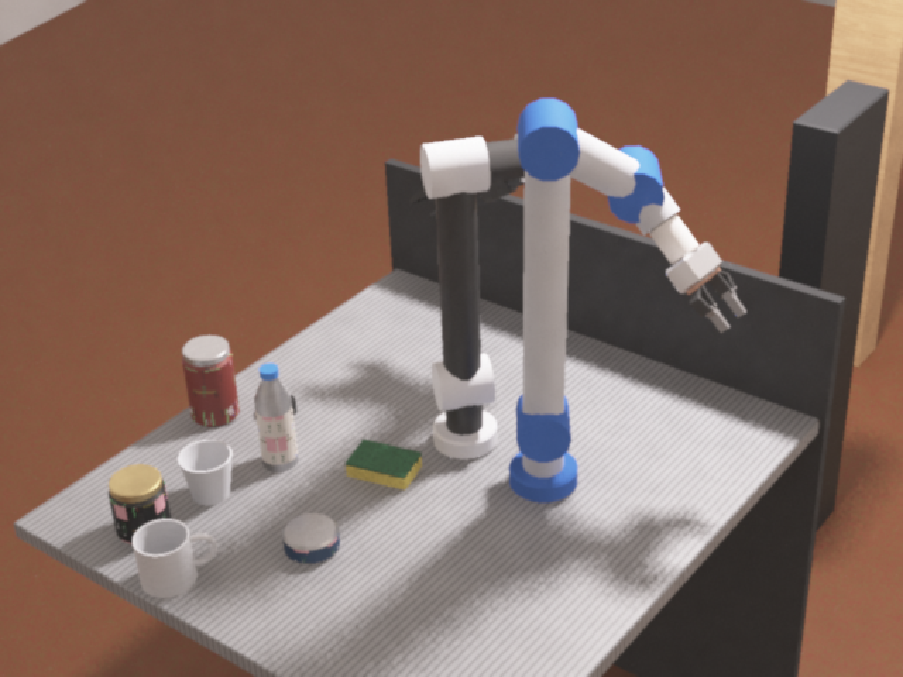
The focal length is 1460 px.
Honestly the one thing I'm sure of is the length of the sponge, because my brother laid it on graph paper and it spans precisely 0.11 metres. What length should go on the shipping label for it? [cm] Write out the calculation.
Actual size ≈ 11.0 cm (as stated)
Answer: 11.0 cm
